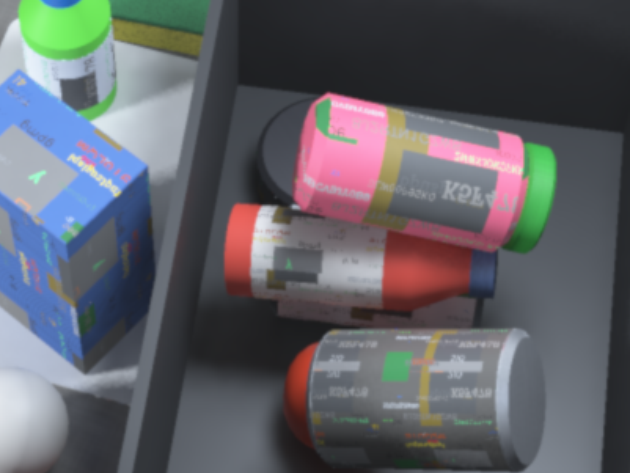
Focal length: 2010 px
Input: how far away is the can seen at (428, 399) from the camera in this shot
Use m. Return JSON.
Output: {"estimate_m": 1.028}
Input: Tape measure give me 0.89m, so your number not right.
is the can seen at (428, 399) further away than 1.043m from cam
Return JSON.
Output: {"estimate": false}
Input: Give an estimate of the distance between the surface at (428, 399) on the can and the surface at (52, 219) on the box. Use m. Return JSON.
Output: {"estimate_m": 0.189}
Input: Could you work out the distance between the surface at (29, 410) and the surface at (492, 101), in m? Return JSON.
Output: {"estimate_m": 0.315}
